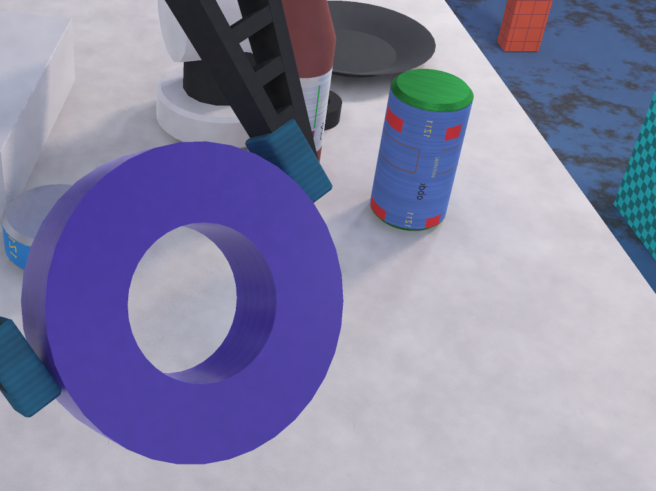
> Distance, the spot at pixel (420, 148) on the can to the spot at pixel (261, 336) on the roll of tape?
60 centimetres
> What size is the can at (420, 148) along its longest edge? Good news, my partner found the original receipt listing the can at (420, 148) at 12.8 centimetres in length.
12.8 centimetres
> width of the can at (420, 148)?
6.1 centimetres
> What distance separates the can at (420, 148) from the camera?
74.8 centimetres
